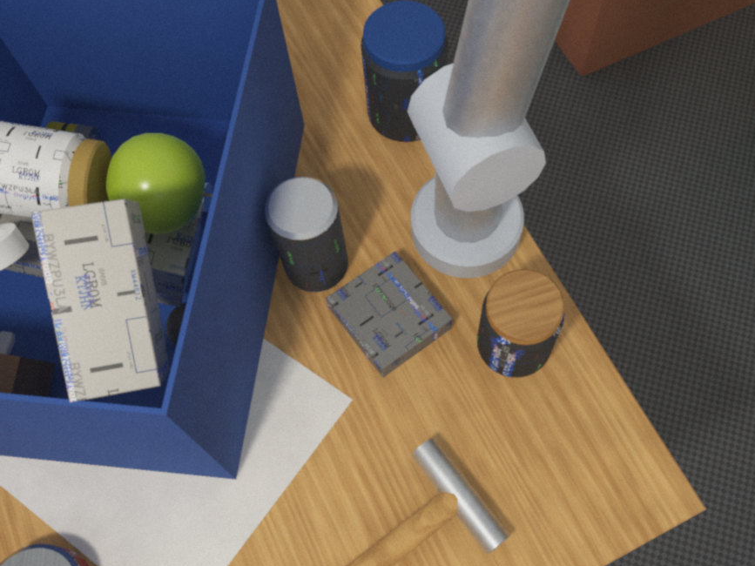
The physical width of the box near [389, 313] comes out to 3.4 in.
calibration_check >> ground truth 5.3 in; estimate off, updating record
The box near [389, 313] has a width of 5.3 in.
